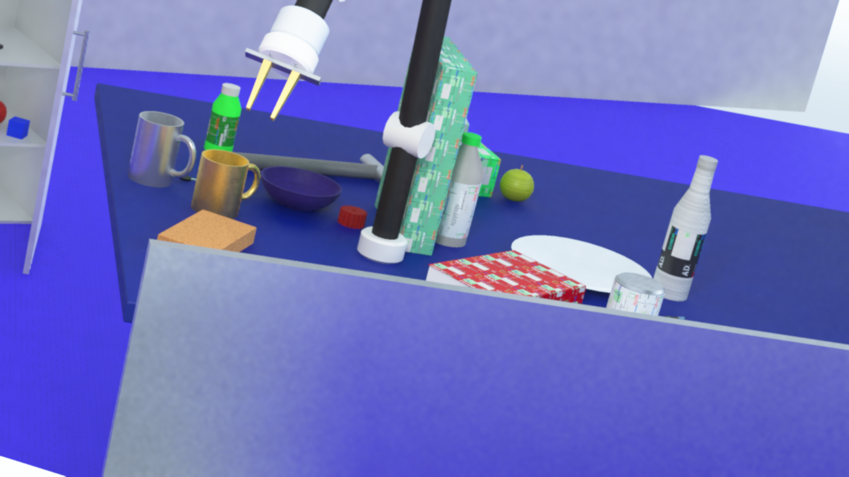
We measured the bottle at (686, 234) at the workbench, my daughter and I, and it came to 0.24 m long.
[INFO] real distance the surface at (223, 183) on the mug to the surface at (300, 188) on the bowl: 0.24 m
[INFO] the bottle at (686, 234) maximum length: 0.24 m
